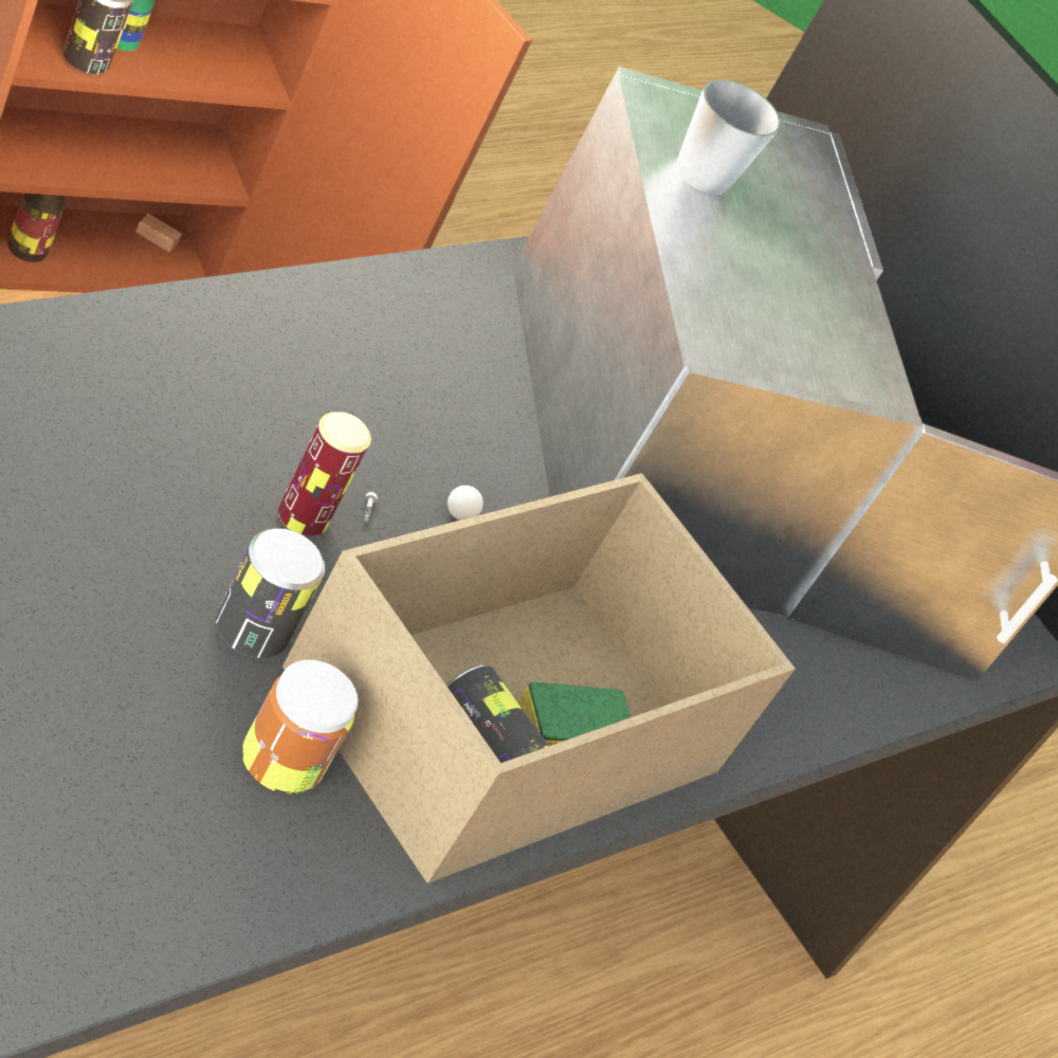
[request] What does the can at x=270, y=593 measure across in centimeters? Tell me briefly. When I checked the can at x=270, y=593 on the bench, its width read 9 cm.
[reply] I'll go with the given 9 cm.
